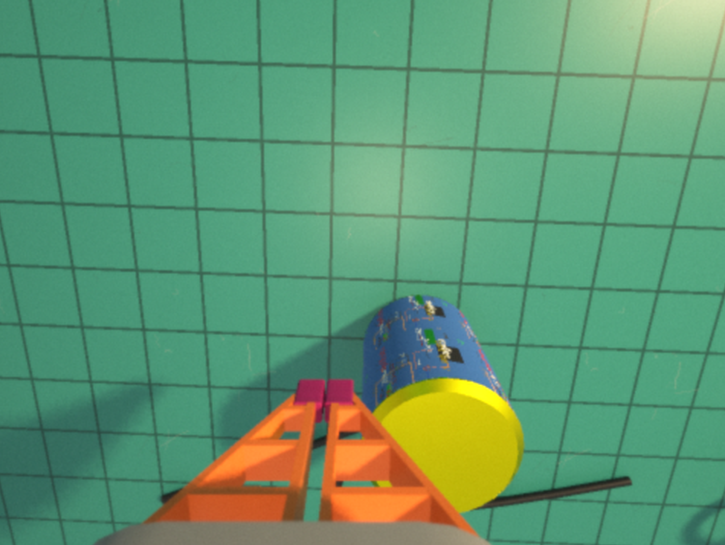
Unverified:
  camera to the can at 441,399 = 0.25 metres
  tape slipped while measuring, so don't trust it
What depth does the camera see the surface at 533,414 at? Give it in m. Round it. 0.32 metres.
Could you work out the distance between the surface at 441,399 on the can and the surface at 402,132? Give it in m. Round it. 0.16 metres.
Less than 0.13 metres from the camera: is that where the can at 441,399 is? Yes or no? No.
